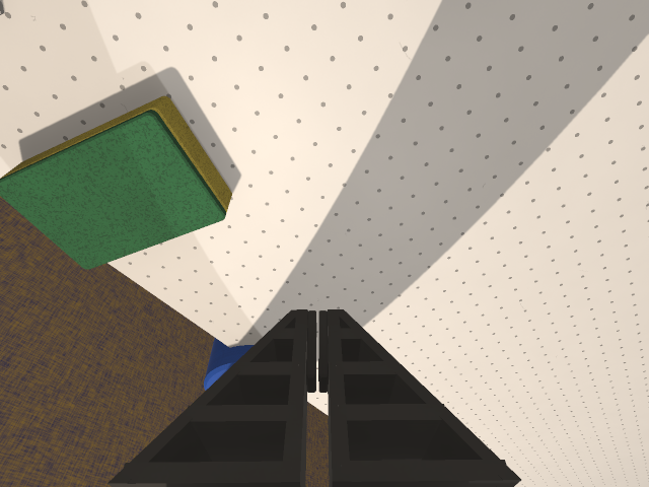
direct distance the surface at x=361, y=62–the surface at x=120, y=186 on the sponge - 0.143 metres.
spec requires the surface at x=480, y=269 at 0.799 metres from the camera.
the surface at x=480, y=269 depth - 0.281 metres.
